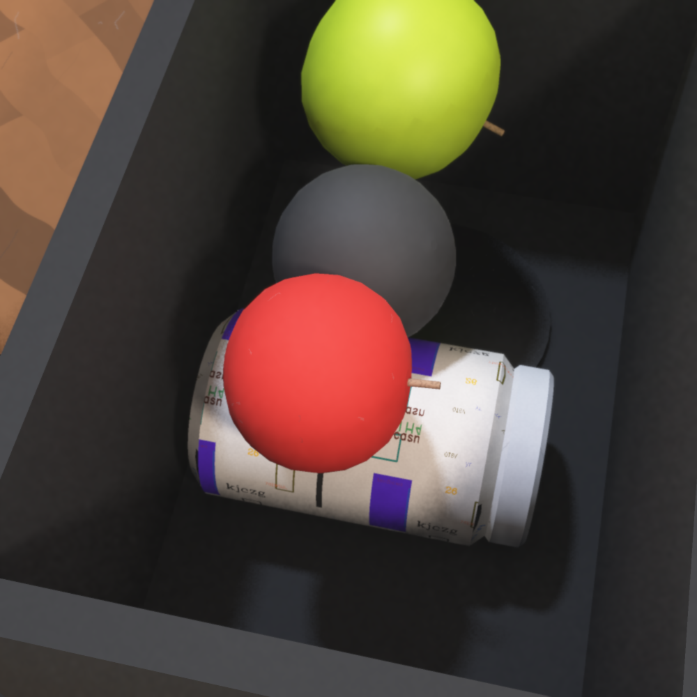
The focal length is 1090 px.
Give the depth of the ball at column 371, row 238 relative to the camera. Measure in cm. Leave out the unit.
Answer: 36.1
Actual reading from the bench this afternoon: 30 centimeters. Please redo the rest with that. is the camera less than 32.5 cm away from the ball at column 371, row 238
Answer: Yes
